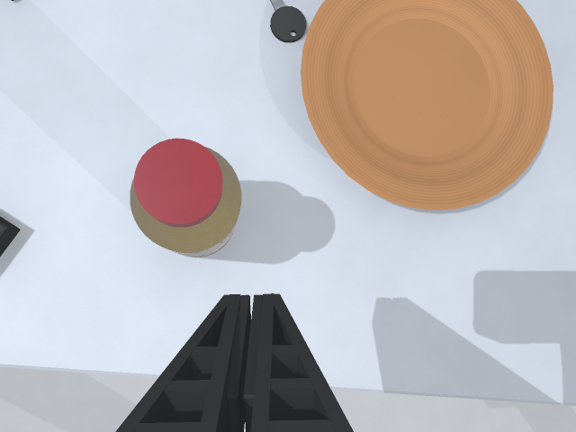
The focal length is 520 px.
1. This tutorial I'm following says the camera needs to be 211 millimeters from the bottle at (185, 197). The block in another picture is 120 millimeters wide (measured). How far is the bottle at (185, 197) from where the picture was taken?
177 millimeters
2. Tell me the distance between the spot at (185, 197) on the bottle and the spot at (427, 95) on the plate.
206 millimeters
